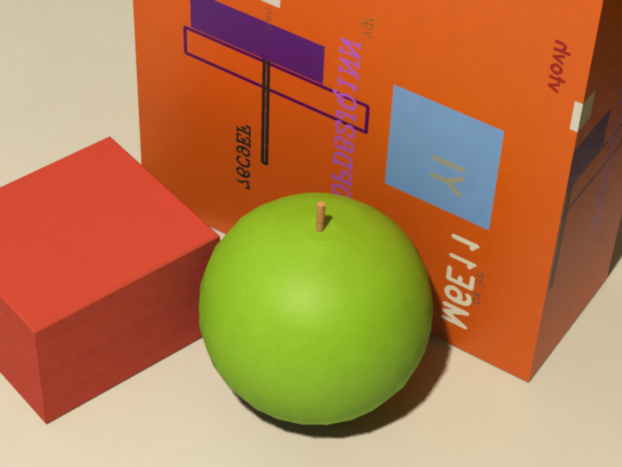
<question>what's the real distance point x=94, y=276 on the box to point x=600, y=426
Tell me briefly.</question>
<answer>~169 mm</answer>
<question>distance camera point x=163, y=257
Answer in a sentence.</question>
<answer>Its depth is about 495 mm.</answer>
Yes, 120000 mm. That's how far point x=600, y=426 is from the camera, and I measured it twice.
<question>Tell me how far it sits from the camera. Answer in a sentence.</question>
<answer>Roughly 508 mm. The 120000 mm figure must have the wrong number or unit.</answer>
